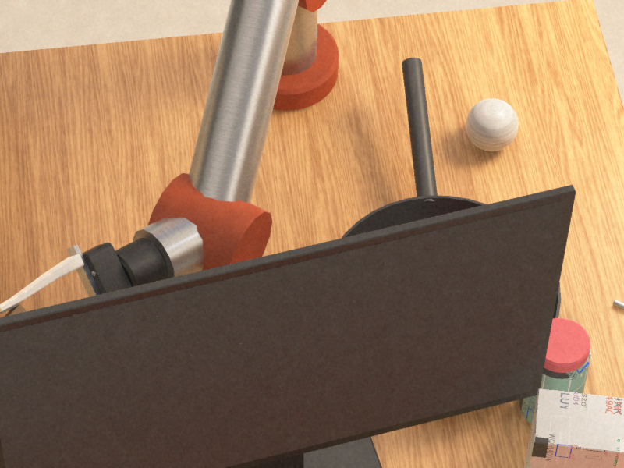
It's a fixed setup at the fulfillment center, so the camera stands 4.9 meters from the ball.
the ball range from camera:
4.9 meters.
